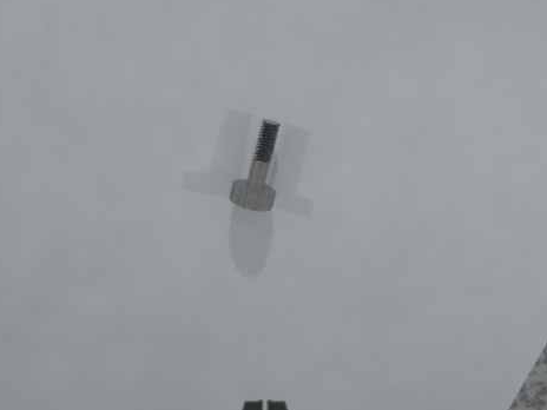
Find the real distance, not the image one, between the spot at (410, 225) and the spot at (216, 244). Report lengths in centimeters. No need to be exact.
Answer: About 14 centimeters.
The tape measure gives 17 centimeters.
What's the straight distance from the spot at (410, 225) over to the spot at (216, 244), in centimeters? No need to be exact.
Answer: 17 centimeters.
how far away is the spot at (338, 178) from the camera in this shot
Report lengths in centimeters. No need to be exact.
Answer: About 38 centimeters.
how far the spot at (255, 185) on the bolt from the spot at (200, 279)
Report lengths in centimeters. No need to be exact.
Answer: About 11 centimeters.
